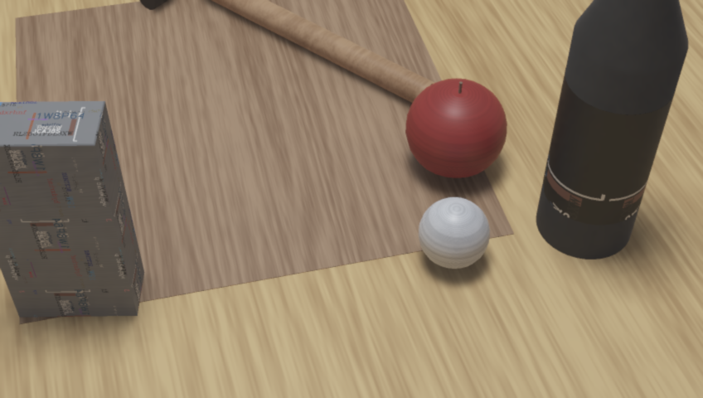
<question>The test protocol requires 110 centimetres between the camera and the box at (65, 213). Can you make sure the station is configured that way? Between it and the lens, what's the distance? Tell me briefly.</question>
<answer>Seen from the camera, the box at (65, 213) lies at a depth of 65.6 centimetres.</answer>
